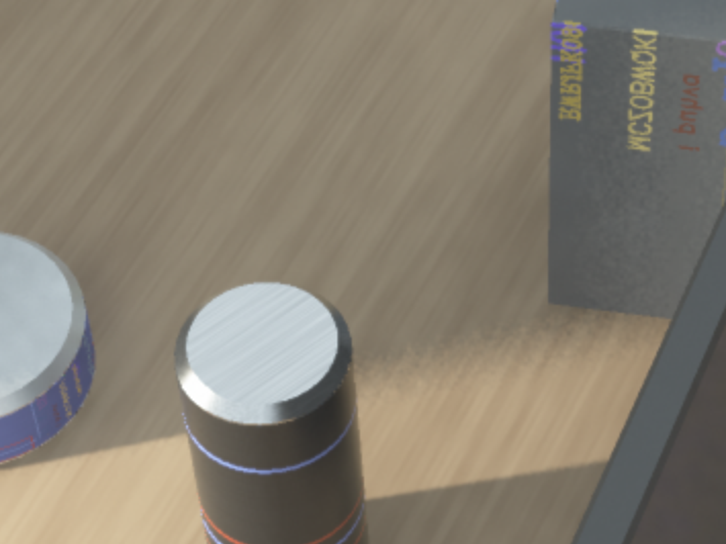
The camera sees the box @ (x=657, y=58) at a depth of 32 inches.
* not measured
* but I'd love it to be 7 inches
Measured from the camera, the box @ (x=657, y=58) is 32 inches away.
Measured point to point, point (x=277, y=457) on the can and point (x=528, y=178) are 10 inches apart.
